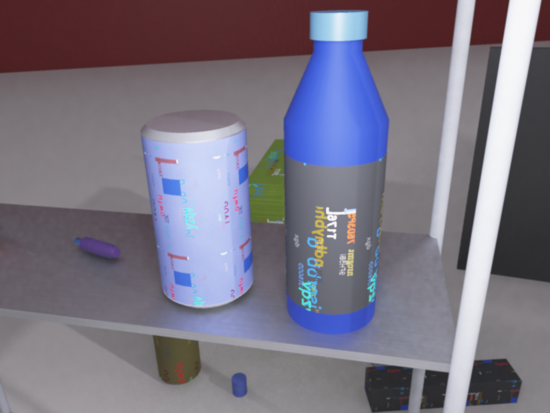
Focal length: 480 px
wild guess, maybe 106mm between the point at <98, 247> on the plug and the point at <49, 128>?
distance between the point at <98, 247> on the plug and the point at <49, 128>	1859mm
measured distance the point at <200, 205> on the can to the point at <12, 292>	169mm
